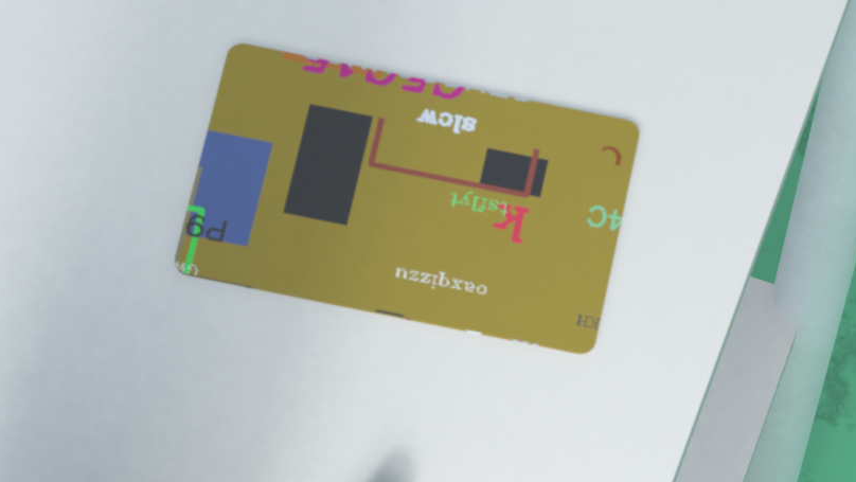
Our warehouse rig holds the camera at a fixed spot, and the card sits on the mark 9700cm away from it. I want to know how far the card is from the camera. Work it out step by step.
9700cm can't be right, so I'll go by the picture.
True size: about 8.6 cm
Edges: (200, 156), (617, 239)
Apparent size = sqrt((617 - 200)^2 + (239 - 156)^2) = 425 px
Focal length: about 4680 px
Depth = focal length * true size / apparent size = 4680 * 8.6 / 425 = 94.7 cm
